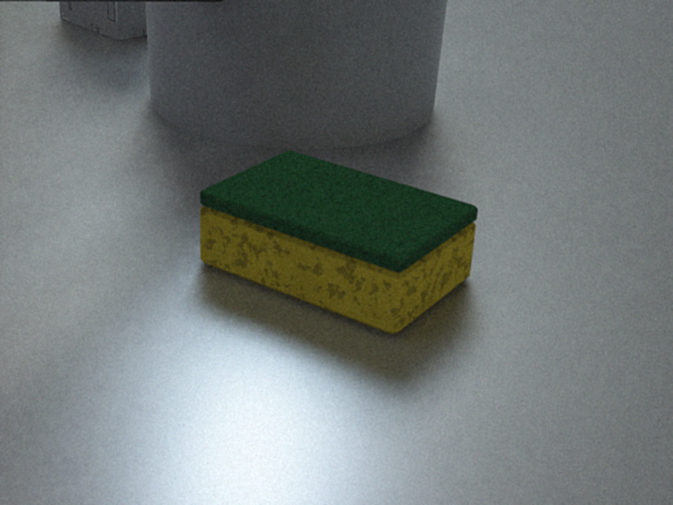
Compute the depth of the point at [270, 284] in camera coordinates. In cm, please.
Approx. 40.9cm.
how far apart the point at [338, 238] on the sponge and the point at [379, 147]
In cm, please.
Approx. 18.2cm.
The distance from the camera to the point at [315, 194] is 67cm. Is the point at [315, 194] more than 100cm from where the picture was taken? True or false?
False.
